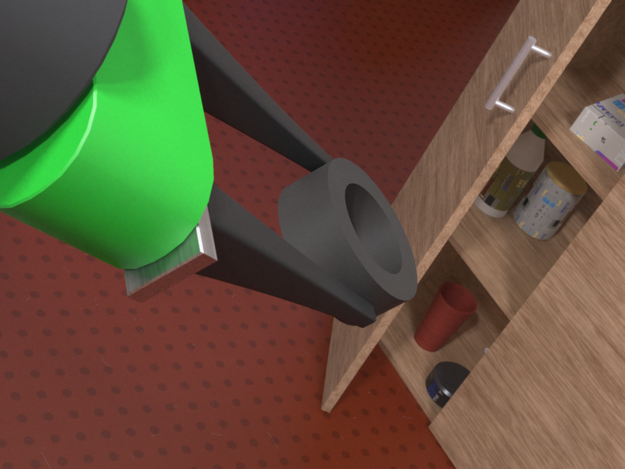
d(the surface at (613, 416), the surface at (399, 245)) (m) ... 1.261
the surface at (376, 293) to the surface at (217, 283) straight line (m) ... 1.533
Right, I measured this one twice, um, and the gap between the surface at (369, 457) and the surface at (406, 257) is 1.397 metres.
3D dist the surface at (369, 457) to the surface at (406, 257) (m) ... 1.397
